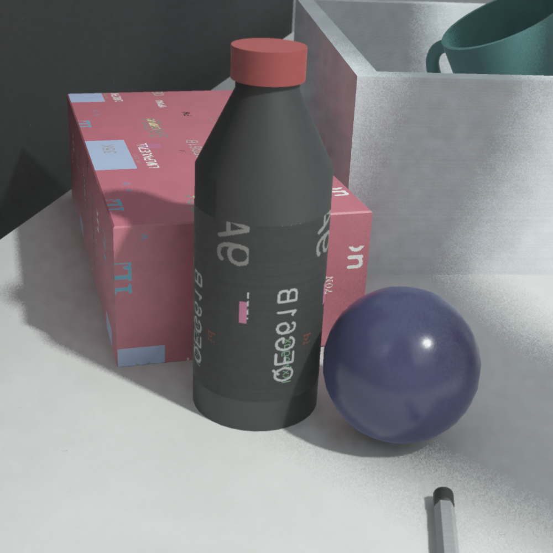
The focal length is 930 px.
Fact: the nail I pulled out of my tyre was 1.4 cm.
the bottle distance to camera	36.8 cm.
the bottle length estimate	16.6 cm.
